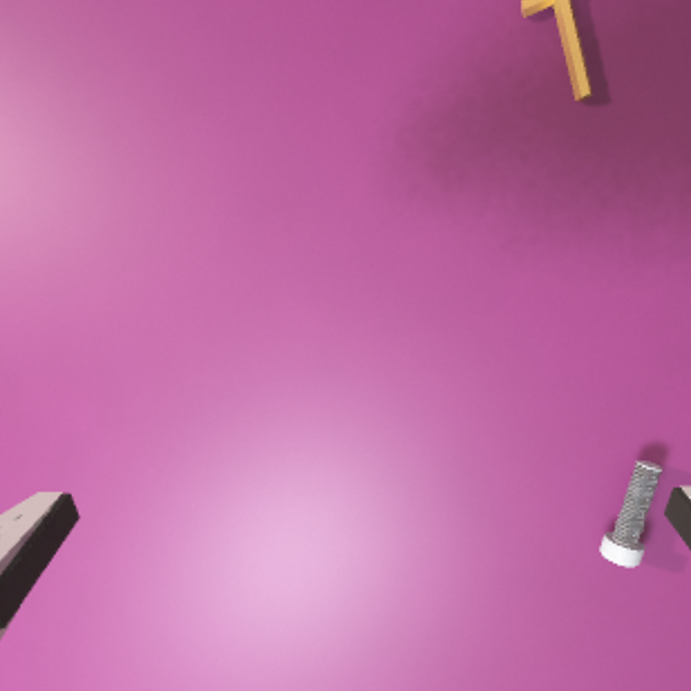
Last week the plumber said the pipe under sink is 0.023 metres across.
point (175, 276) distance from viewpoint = 0.2 metres
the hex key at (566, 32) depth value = 0.16 metres
